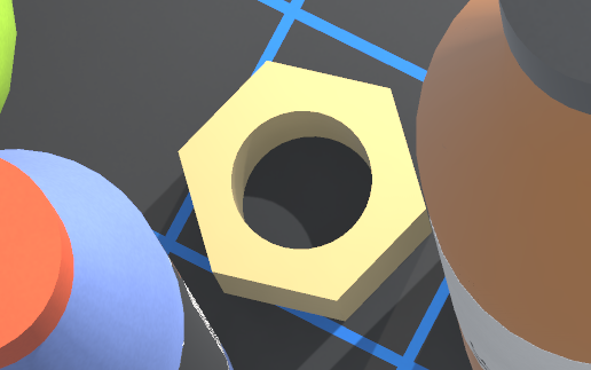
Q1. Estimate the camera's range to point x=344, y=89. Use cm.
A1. 72

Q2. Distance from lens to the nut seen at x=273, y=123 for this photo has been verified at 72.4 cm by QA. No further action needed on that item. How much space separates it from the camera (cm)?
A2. 72.4

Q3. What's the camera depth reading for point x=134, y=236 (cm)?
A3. 62.2

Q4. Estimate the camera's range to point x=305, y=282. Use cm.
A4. 71.4

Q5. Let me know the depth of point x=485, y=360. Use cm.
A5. 67.3

